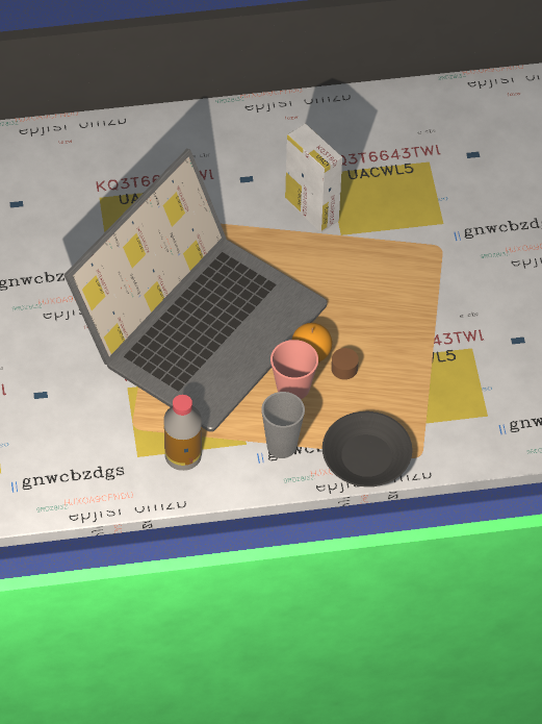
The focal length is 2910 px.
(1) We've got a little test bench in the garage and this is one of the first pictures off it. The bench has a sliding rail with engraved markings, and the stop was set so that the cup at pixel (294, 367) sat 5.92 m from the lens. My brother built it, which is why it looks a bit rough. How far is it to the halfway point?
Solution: 2.96 m
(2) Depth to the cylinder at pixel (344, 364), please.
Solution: 5.91 m
